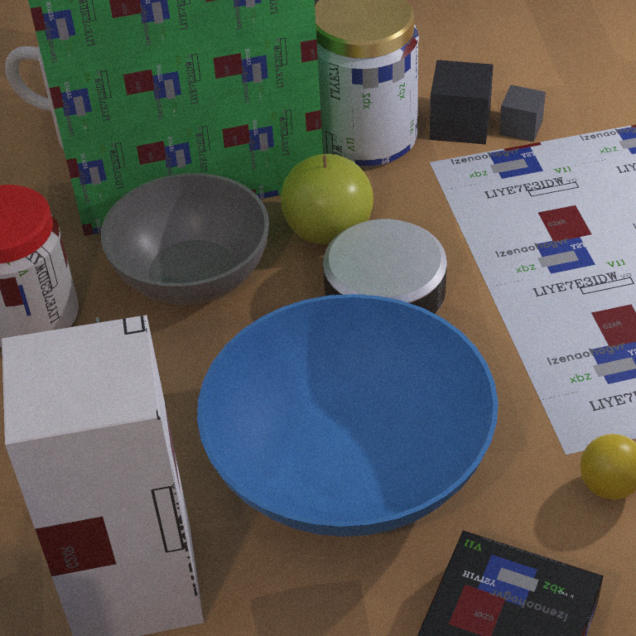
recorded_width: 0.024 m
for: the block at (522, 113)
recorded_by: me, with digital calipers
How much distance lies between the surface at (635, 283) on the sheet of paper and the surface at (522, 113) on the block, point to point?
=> about 0.129 m
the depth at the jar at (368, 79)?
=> about 0.685 m
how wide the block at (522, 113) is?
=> 0.024 m
